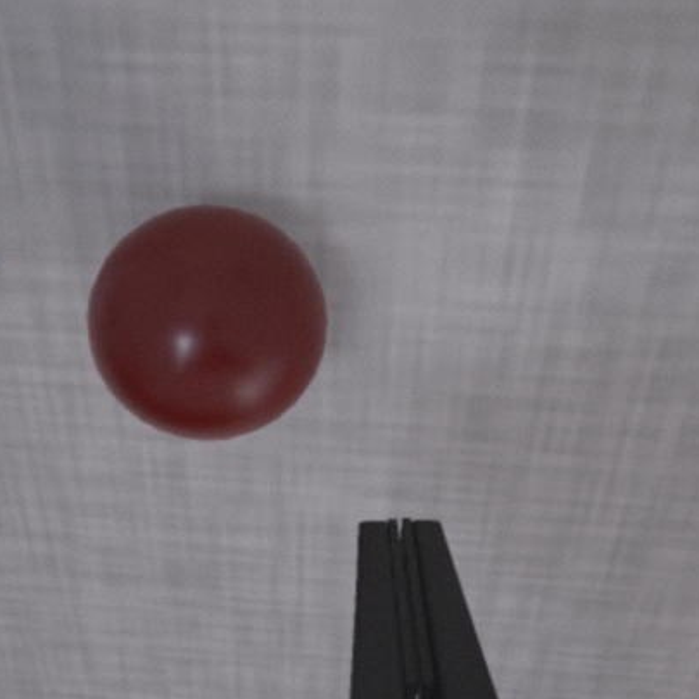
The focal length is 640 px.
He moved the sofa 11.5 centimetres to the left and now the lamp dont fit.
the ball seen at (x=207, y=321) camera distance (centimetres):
12.8
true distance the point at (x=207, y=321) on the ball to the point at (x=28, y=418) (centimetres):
11.1
